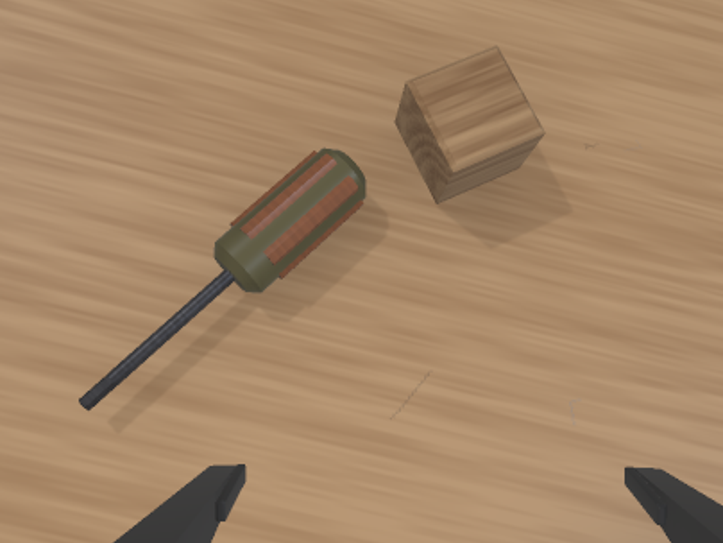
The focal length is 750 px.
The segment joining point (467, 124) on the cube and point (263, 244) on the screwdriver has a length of 6.7 cm.
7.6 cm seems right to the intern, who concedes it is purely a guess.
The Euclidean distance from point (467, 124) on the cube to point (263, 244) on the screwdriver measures 6.7 cm.
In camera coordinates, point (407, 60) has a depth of 25.2 cm.
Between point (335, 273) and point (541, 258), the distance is 6.6 cm.
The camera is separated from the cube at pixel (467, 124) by 21.4 cm.
